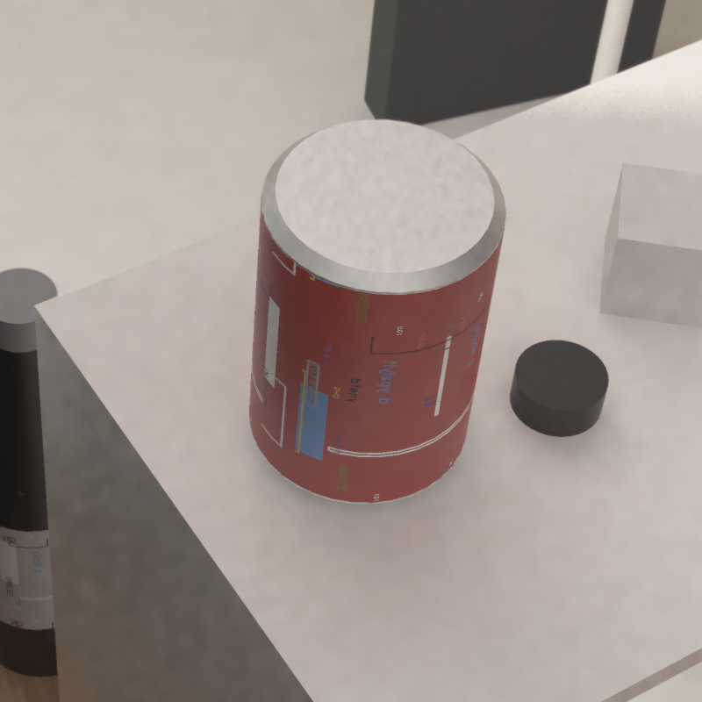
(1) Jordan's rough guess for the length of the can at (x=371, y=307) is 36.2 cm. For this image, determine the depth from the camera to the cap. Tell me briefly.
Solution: It's roughly 68.9 cm from the lens.
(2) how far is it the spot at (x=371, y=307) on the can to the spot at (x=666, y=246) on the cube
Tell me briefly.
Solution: approx 15.4 cm
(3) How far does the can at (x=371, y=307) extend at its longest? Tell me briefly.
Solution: 12.6 cm, roughly.
